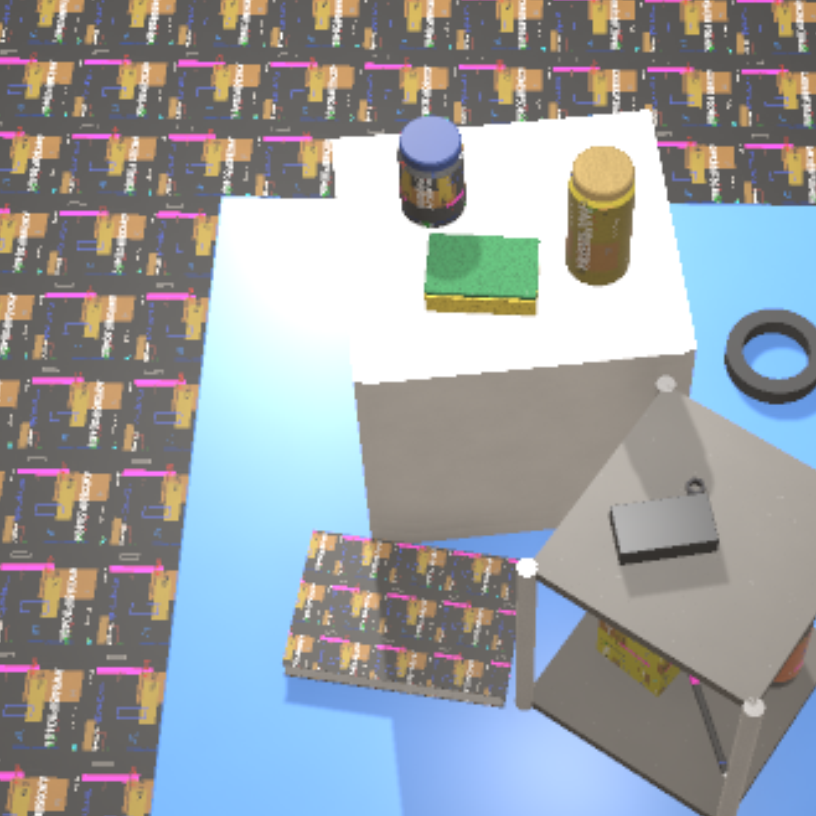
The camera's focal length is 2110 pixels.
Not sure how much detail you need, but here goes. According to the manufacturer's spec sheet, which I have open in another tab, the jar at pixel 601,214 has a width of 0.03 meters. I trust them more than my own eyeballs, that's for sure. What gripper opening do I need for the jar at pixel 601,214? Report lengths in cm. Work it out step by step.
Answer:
Physical size = 3.0 cm (as stated)
So the width is 3.0 cm.
